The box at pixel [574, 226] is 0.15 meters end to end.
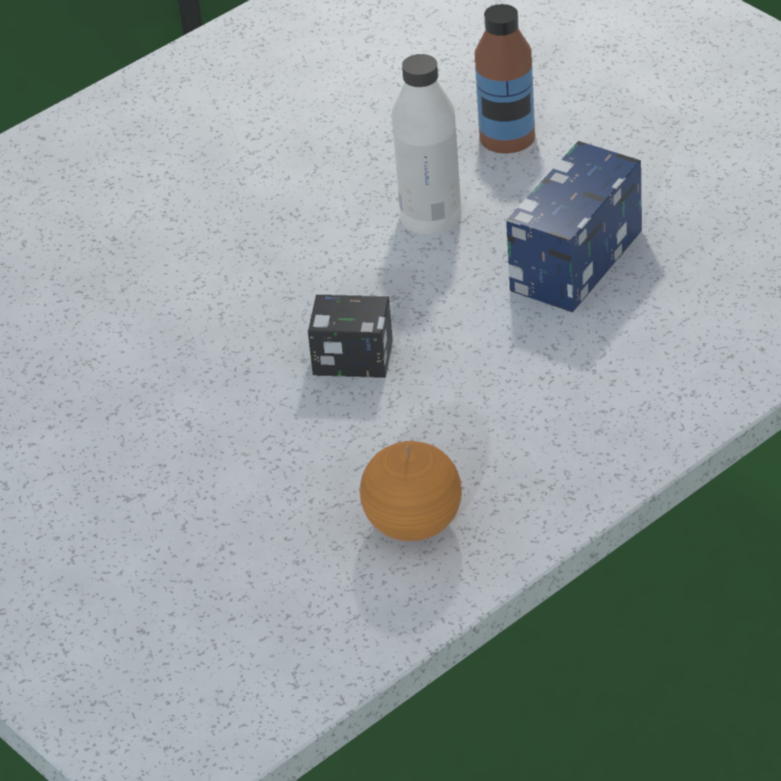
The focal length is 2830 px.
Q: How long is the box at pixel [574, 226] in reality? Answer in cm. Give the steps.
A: Physical size: about 15.0 cm (your figure)
No estimate is needed, so the answer is 15.0 cm.
